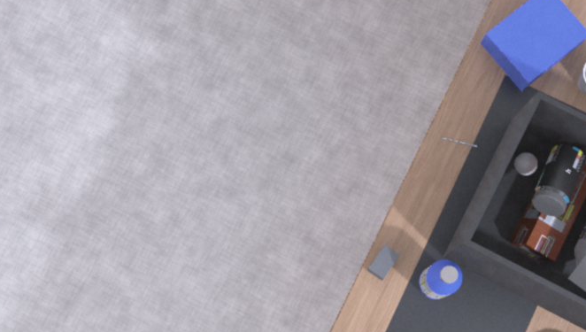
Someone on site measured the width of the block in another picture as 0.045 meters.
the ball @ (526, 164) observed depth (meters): 2.15
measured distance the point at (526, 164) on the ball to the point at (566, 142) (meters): 0.08
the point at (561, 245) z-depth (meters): 2.1
